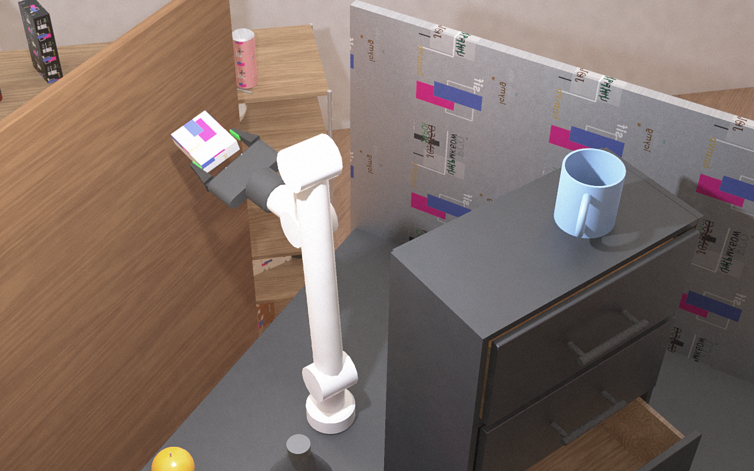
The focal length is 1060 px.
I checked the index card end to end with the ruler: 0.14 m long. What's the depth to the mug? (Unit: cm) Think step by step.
Actual size ≈ 7.5 cm
Opposite edges: (558, 188), (619, 198)
Size in the image = √((619 - 558)² + (198 - 188)²) = 62 px
Depth = focal length × actual size / size in the image = 1060 × 7.5 / 62 = 128.2 cm
